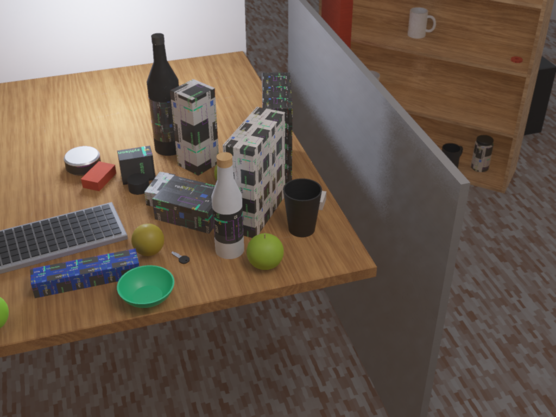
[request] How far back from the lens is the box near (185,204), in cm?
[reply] 156 centimeters
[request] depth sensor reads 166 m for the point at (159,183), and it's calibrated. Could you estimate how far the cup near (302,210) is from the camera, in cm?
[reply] 151 centimeters
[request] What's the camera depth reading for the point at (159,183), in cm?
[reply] I think there's been a mix-up: it looks like 166 centimeters, not 166 m.
